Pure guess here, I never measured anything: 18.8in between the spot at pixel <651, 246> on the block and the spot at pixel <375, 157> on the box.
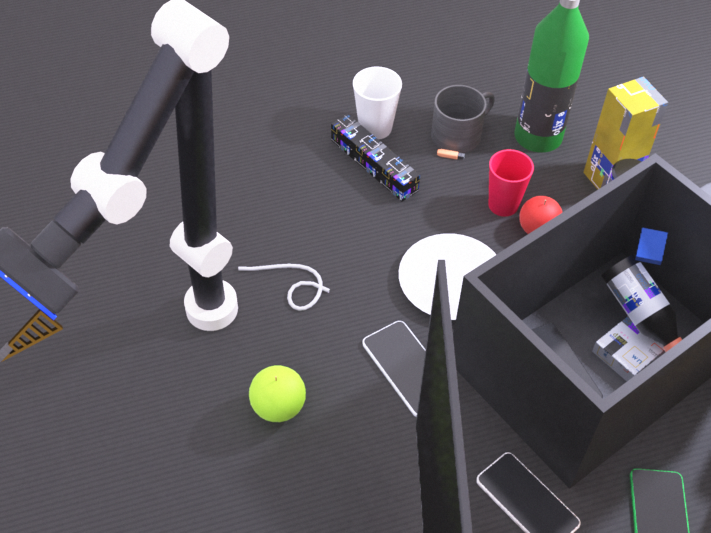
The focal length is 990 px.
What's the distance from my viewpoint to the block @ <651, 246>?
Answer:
57.5in
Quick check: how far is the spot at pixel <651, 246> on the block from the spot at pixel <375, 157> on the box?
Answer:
19.4in
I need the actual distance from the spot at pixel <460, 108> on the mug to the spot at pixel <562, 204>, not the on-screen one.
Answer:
10.4in
